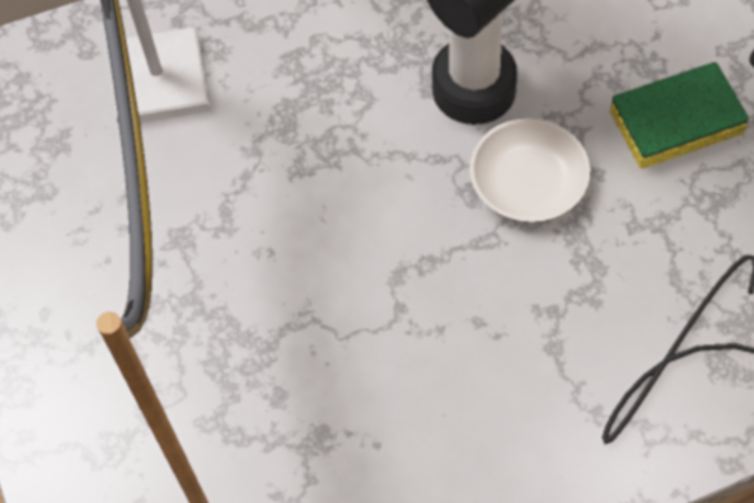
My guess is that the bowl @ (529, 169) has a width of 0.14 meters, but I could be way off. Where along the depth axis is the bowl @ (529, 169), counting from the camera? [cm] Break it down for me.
Actual size ≈ 10.1 cm
Endpoints: (470, 169), (588, 169)
Size in pixels = 588 − 470 = 118 px
Focal length ≈ 1420 px
Depth = focal length × actual size ÷ size in pixels = 1420 × 10.1 ÷ 118 = 121.5 cm
